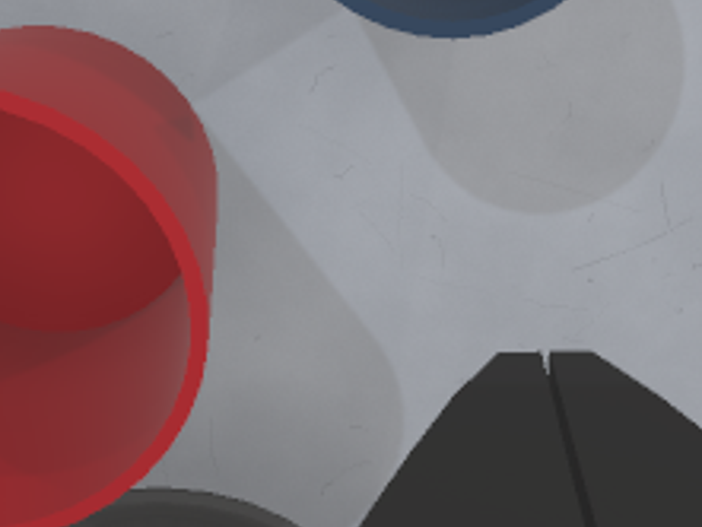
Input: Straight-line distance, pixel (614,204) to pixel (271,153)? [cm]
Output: 9.5
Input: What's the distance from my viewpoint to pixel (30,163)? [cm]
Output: 27.2
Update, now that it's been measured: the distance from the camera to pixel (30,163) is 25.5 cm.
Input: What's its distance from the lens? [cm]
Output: 25.5
